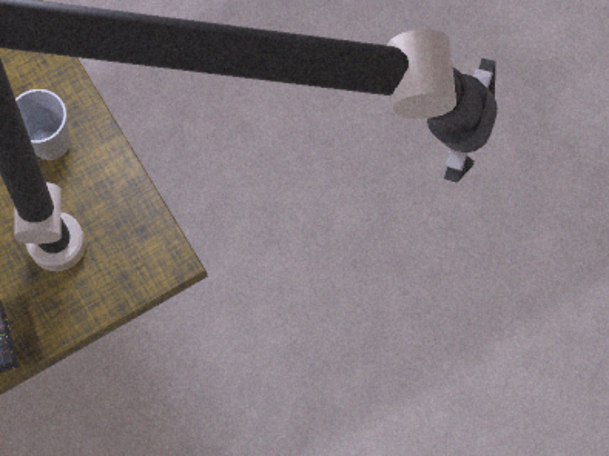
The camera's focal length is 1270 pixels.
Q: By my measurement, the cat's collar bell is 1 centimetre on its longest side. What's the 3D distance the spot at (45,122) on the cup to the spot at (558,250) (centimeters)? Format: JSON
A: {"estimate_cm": 125.2}
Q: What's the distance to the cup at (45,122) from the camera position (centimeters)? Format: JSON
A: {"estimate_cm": 177.1}
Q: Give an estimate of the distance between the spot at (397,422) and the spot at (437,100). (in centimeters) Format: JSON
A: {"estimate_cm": 146.3}
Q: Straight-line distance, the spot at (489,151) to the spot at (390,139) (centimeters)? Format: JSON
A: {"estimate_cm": 21.1}
